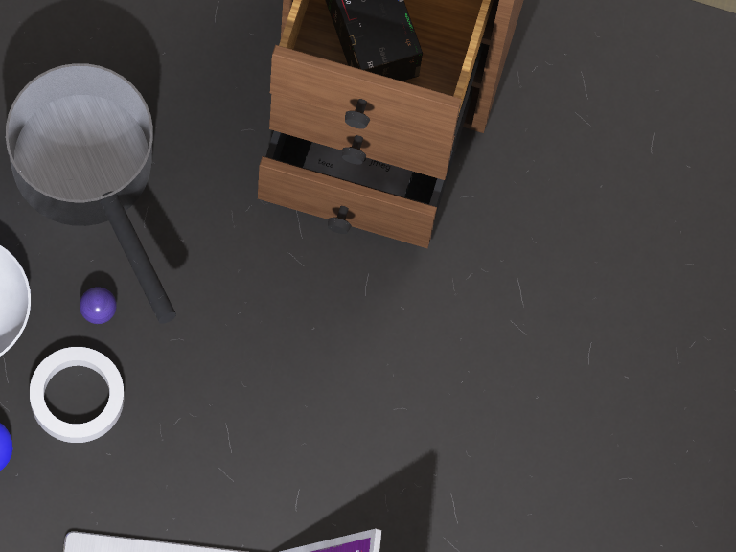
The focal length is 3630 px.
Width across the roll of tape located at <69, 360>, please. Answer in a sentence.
Edge to edge, the roll of tape located at <69, 360> spans 0.11m.
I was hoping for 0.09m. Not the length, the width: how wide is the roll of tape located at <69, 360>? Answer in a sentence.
The width across the roll of tape located at <69, 360> works out to 0.11m.
